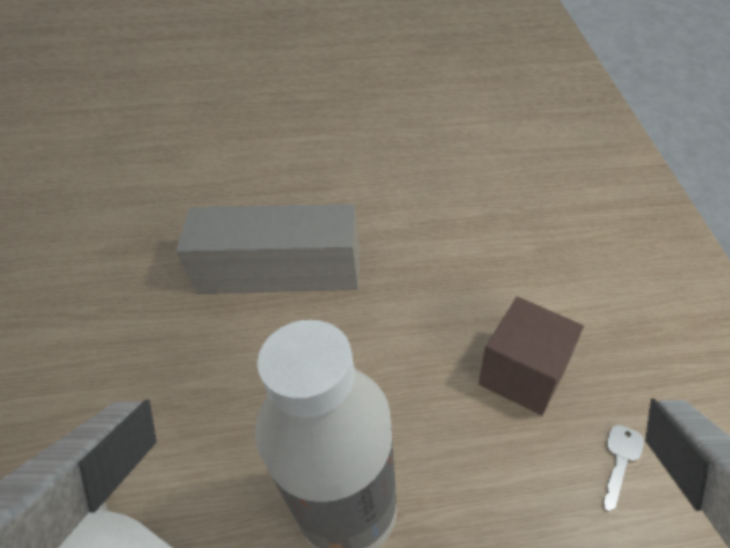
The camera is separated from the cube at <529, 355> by 11.8 in.
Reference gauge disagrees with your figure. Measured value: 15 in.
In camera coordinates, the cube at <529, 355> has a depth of 15 in.
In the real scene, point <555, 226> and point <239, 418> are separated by 13.7 in, point to point.
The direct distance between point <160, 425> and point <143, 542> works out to 9.3 in.
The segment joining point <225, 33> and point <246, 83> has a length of 5.6 in.
